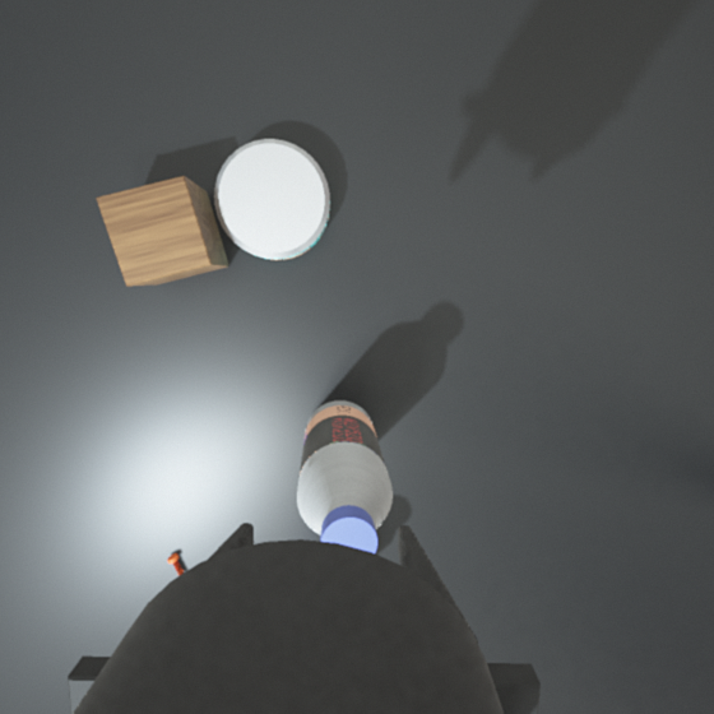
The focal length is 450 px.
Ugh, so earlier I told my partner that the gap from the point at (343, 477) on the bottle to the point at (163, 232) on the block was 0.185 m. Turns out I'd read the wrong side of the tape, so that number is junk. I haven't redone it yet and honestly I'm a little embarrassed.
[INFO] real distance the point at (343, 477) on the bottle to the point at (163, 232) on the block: 0.203 m
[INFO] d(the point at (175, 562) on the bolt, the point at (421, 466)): 0.24 m
